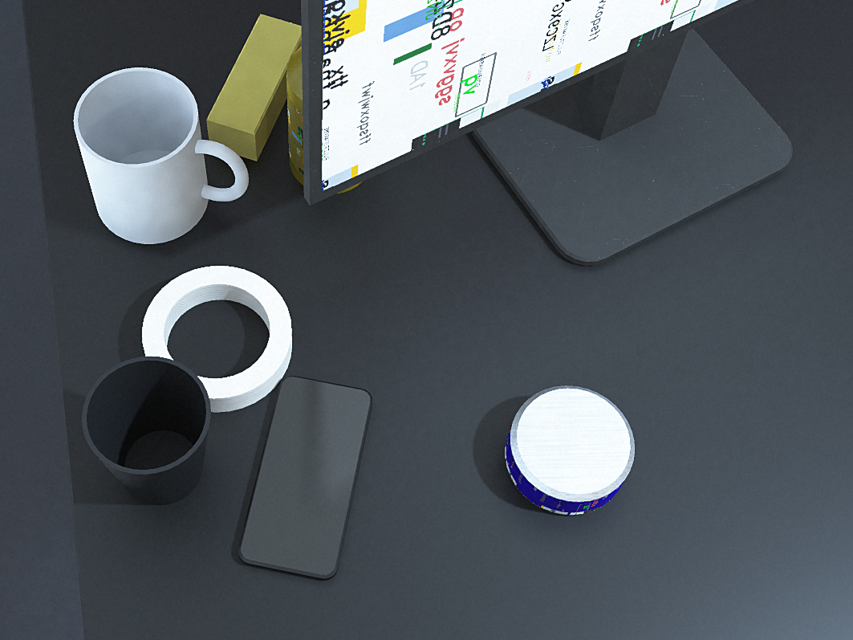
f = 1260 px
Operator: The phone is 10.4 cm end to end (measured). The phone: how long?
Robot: 10.4 cm.
